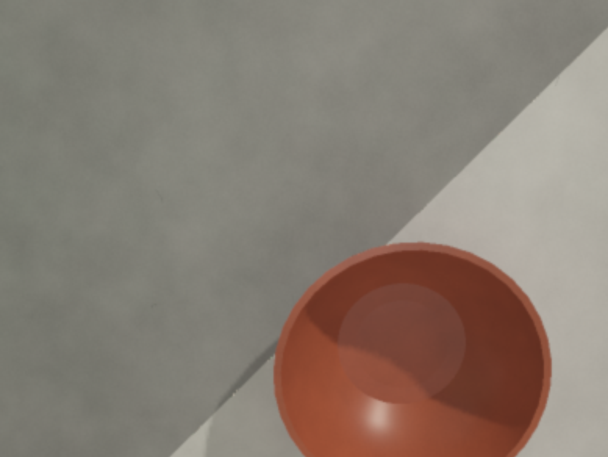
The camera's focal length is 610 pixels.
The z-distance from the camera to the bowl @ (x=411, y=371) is 0.27 m.
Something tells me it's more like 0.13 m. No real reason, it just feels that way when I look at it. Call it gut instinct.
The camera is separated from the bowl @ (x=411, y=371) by 0.27 m.
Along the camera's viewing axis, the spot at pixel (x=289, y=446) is 0.283 m out.
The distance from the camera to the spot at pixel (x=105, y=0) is 0.253 m.
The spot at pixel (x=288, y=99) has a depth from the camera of 0.256 m.
